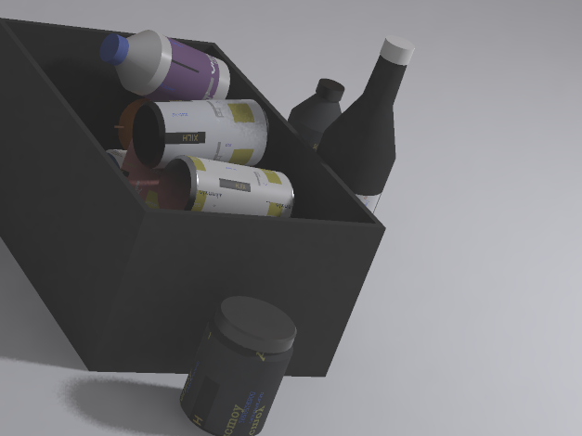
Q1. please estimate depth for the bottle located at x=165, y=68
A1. 2.16 m.

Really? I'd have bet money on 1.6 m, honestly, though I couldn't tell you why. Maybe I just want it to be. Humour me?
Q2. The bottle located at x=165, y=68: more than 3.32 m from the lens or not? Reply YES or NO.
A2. NO.

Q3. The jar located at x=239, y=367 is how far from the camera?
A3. The camera is 1.88 m from the jar located at x=239, y=367.

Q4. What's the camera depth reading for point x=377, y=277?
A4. Approximately 2.32 m.

